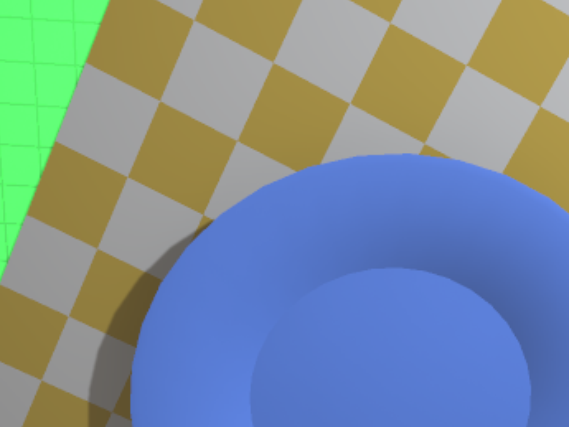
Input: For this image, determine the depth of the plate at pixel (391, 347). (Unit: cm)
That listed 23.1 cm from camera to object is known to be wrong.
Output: 19.3 centimeters
